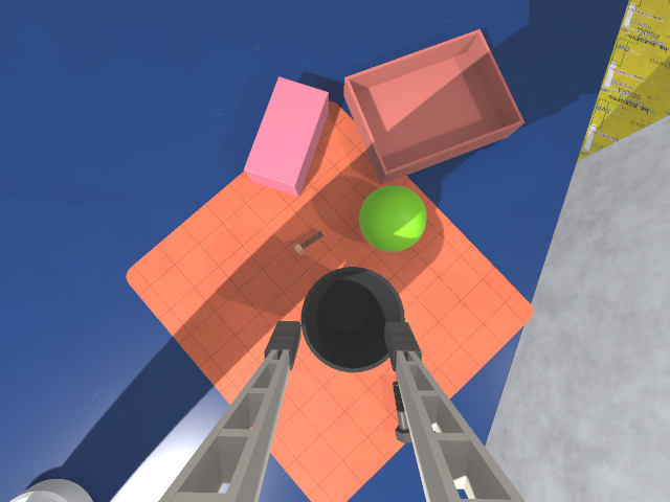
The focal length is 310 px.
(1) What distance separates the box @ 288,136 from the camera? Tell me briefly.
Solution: Its depth is about 316 mm.
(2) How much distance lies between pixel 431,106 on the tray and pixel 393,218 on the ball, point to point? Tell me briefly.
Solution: Close to 170 mm.
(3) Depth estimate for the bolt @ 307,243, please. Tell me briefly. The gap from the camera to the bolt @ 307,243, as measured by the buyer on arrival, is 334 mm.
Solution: I'll go with the given 334 mm.
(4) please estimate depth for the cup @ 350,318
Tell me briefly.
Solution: The depth is 330 mm.
